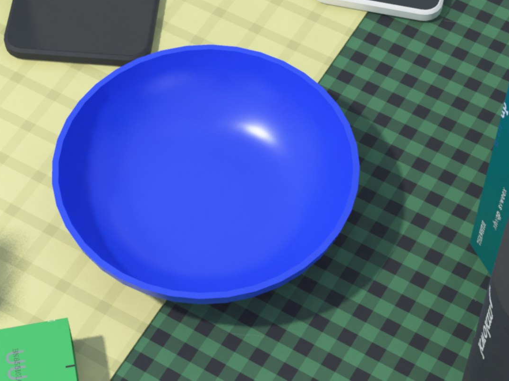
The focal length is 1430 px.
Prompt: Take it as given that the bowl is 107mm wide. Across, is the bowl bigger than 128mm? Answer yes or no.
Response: no

